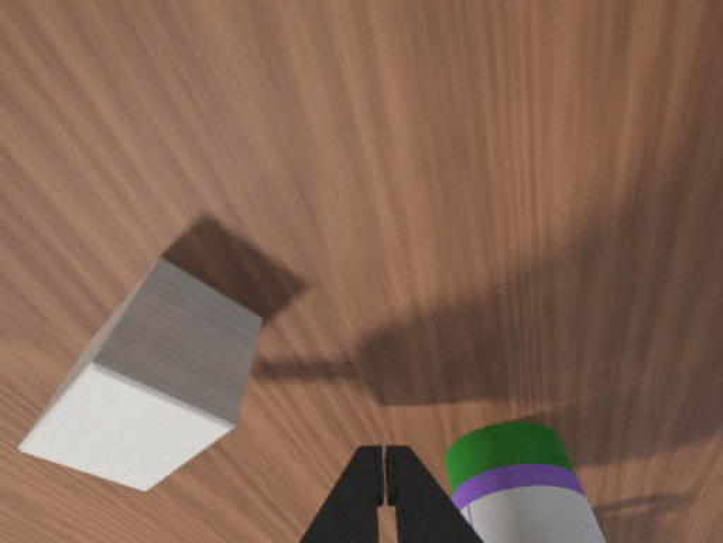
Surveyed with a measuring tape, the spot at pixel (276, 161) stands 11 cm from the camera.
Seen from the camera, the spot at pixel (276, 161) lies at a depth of 11 cm.
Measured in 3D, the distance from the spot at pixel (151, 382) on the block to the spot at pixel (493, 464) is 14.7 cm.
